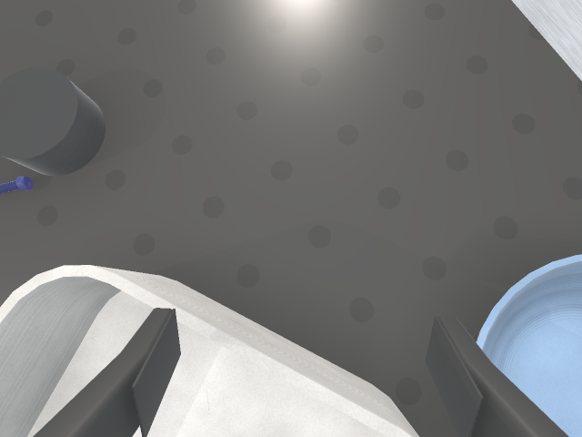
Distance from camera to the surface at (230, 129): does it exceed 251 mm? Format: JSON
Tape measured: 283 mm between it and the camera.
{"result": true}
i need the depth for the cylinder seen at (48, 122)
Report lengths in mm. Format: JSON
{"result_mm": 255}
